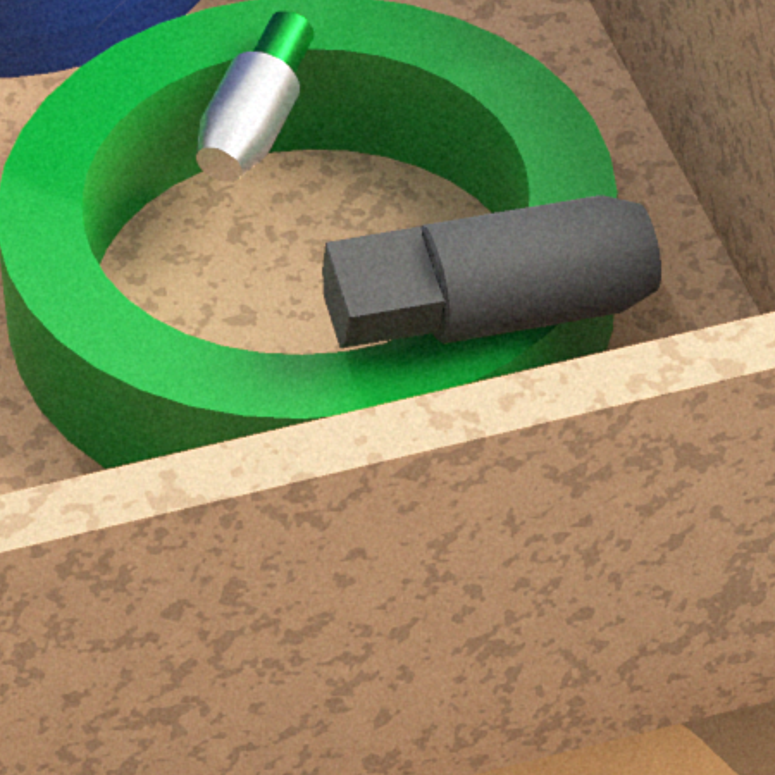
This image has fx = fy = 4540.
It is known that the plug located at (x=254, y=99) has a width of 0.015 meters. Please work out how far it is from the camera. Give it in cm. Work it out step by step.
Actual size = 1.5 cm (from the question)
Edges: (223, 77), (288, 113)
Apparent size = √((288 − 223)² + (113 − 77)²) = 74 px
Distance from the camera = focal length × actual size ÷ apparent size = 4540 × 1.5 ÷ 74 = 92.0 cm
